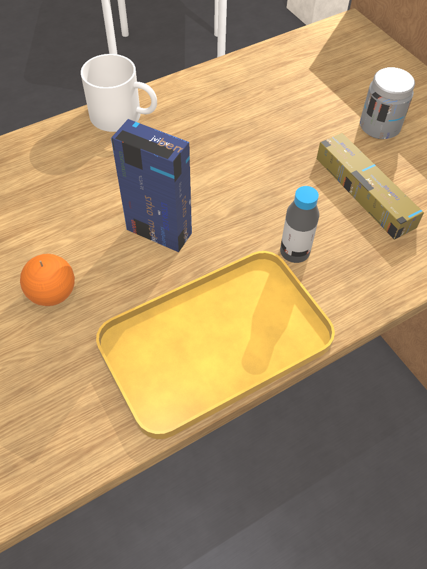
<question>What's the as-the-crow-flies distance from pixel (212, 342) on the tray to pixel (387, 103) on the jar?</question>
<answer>Around 47.9 cm.</answer>
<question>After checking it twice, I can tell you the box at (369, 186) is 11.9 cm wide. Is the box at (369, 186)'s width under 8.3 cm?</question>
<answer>No.</answer>
